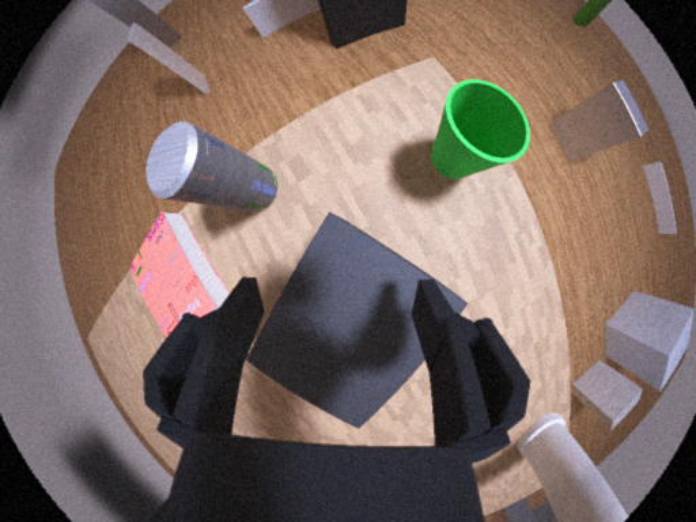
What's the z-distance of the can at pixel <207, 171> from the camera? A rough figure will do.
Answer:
12 cm
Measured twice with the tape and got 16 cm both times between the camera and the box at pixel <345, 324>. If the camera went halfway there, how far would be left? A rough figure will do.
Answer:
8 cm
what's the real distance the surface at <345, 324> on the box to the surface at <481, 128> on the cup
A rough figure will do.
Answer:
20 cm
